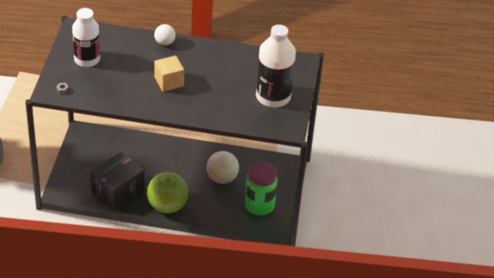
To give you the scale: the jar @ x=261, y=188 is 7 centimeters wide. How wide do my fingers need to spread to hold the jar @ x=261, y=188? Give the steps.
Real size = 7.0 cm (from the question)
Answer: 7.0 cm
